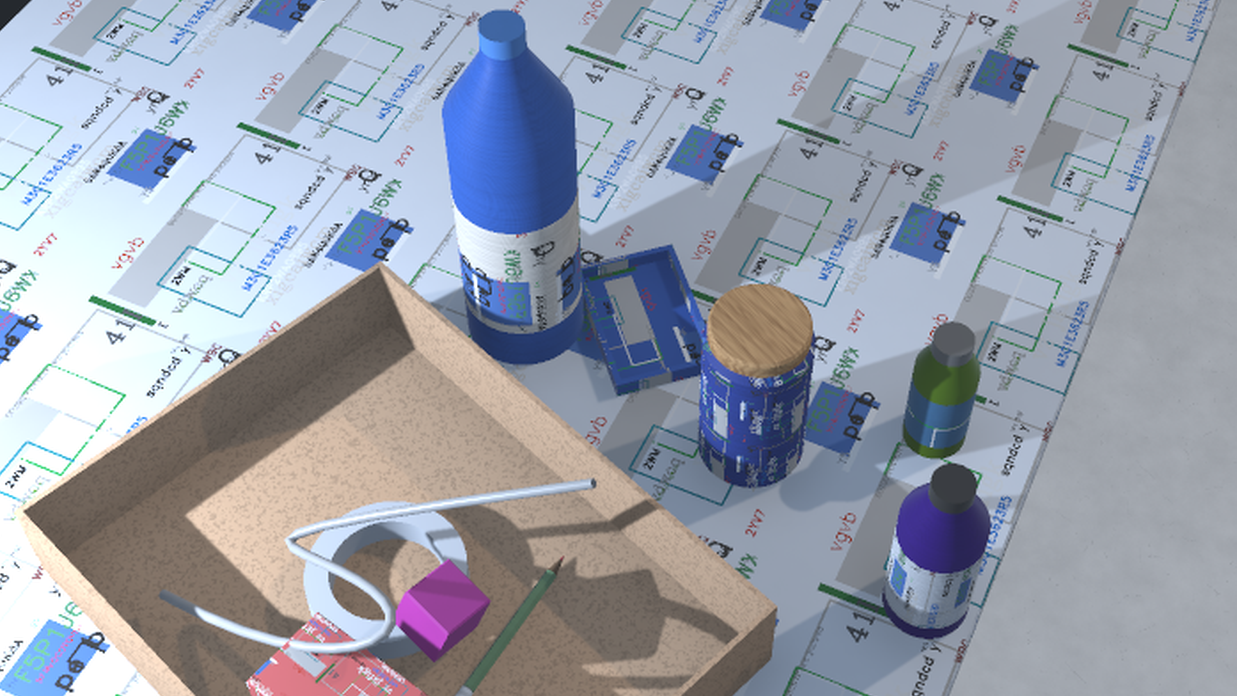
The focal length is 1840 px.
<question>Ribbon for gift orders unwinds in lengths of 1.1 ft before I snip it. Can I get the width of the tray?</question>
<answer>0.3 ft</answer>
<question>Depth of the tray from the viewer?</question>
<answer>4.7 ft</answer>
